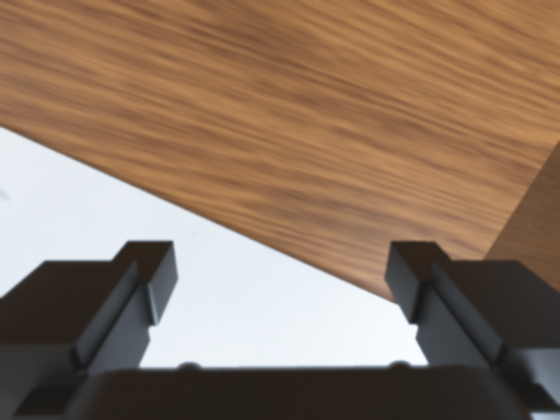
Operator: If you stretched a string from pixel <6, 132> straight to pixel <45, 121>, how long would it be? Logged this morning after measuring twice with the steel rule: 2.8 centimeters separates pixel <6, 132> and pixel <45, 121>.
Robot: 2.8 centimeters.
